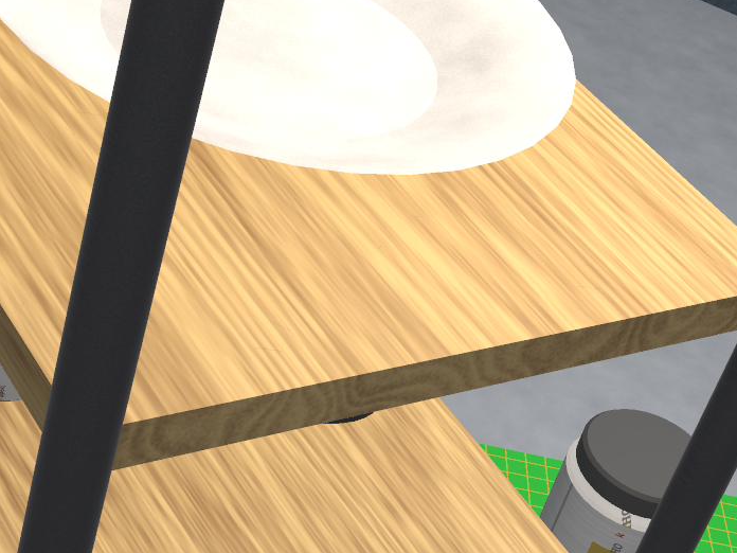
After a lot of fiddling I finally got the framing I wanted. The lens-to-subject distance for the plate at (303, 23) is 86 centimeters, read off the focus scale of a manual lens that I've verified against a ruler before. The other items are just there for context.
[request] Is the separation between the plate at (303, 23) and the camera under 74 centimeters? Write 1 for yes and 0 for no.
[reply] 0
